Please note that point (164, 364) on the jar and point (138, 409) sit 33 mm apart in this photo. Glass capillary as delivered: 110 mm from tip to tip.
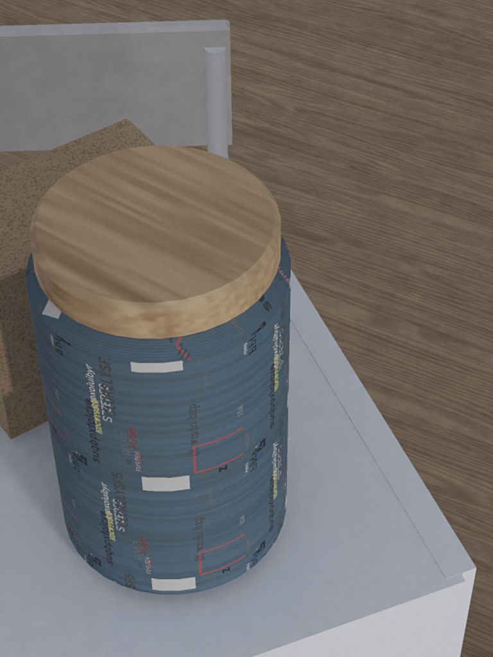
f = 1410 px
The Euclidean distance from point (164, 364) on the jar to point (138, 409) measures 33 mm.
